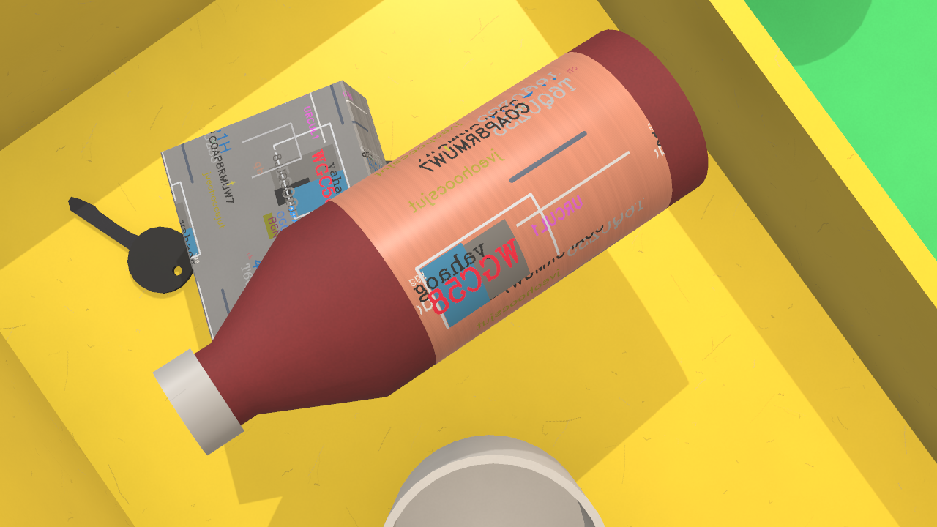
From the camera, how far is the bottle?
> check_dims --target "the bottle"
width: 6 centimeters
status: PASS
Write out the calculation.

Real size = 6.0 cm (given)
Edge pixels: (376, 171), (483, 331)
Size in pixels = sqrt((483 - 376)^2 + (331 - 171)^2) = 192 px
Focal length: about 1210 px
Distance = focal length * real size / size in pixels = 1210 * 6.0 / 192 = 37.8 cm
